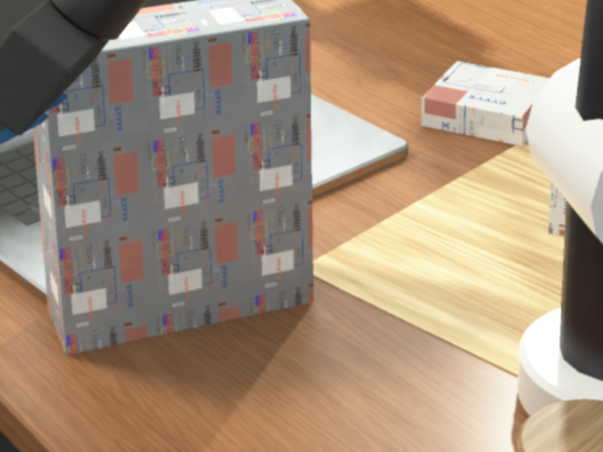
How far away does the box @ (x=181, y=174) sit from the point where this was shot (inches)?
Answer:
42.1 in
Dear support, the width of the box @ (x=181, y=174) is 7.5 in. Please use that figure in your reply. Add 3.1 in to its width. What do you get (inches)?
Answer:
10.6 in
